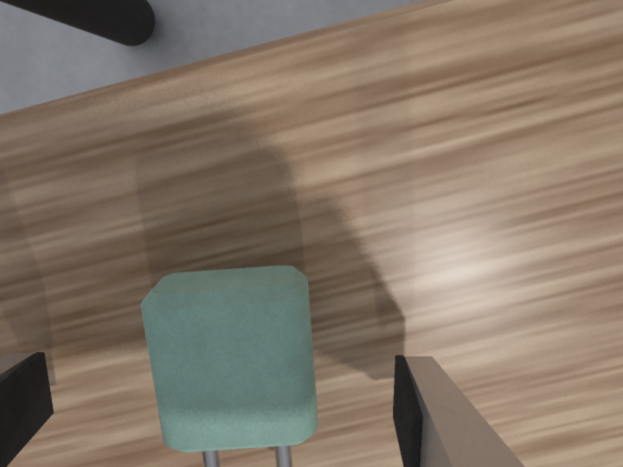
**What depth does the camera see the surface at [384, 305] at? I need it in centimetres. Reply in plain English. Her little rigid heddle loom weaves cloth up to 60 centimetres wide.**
The camera is 13.1 centimetres from the surface at [384, 305].

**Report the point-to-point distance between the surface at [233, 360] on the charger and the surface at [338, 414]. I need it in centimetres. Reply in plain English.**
They're about 4.3 centimetres apart.

